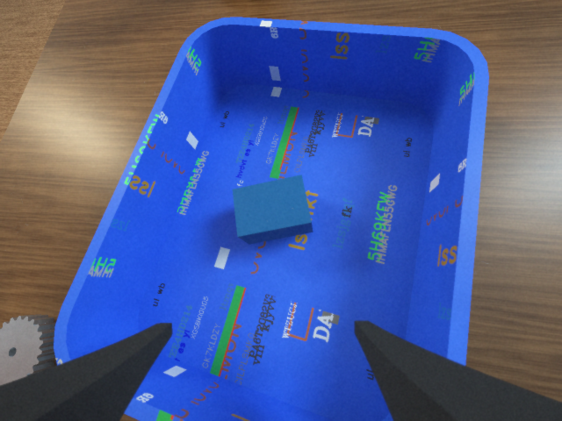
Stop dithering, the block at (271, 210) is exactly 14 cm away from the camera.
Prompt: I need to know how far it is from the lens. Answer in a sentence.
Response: The depth is 14 cm.

